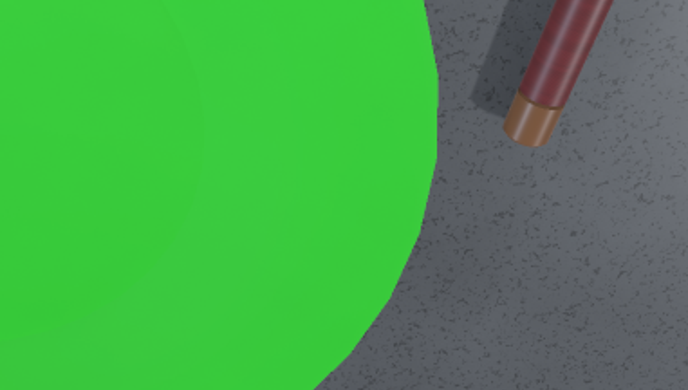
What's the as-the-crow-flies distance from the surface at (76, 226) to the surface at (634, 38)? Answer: Approx. 150 mm
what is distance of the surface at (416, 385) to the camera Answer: Approx. 331 mm
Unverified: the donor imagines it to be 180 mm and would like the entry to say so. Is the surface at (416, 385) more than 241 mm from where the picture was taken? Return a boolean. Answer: True
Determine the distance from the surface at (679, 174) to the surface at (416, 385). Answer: Approx. 102 mm
